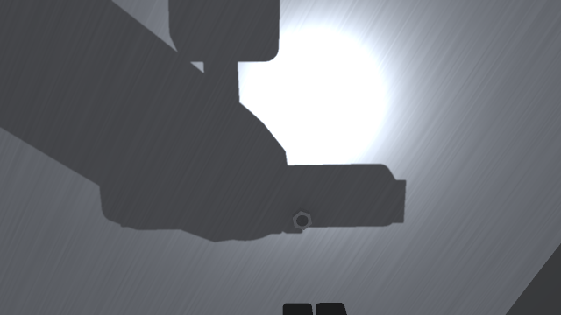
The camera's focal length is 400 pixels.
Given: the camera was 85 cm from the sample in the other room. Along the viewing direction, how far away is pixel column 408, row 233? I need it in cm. Depth: 22 cm.
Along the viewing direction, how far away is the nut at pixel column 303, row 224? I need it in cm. Depth: 21.5 cm.
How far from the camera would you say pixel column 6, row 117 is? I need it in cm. The camera is 20.5 cm from pixel column 6, row 117.
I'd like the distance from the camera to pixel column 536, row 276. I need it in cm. It's about 22.8 cm away.
